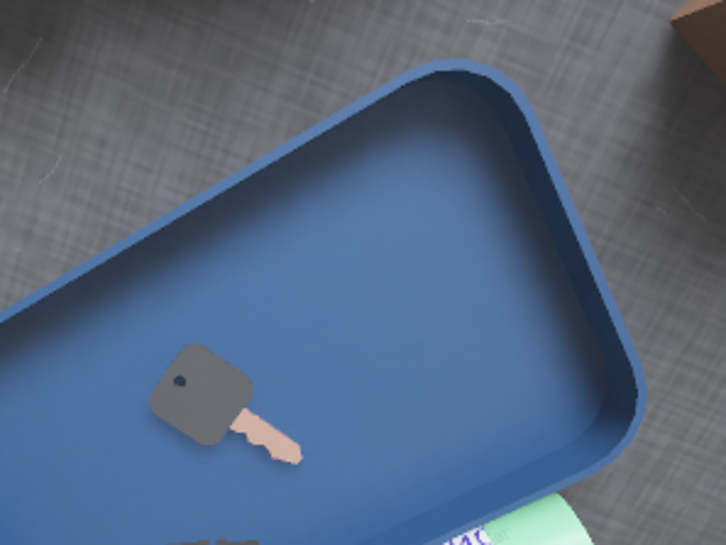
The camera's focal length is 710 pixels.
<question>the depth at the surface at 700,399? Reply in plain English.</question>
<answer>That's 9.2 inches.</answer>
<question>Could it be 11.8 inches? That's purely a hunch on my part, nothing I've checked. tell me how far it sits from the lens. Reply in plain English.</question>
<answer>Roughly 9.2 inches.</answer>
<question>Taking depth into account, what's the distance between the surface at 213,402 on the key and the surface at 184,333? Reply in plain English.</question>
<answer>They're about 0.9 inches apart.</answer>
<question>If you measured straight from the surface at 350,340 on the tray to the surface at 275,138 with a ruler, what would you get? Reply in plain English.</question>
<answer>Just about 2.4 inches.</answer>
